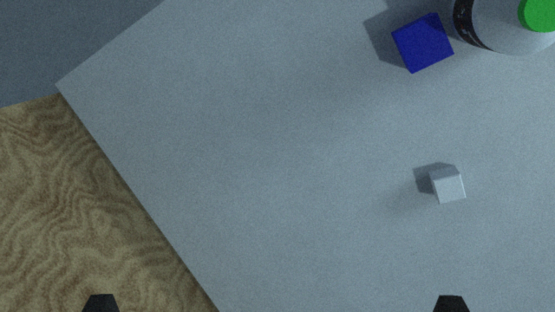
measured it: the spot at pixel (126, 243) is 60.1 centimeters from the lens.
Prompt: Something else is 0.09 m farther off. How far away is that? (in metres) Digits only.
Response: 0.691

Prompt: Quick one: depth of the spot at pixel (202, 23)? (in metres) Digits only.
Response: 0.473

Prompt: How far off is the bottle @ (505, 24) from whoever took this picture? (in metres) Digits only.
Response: 0.322

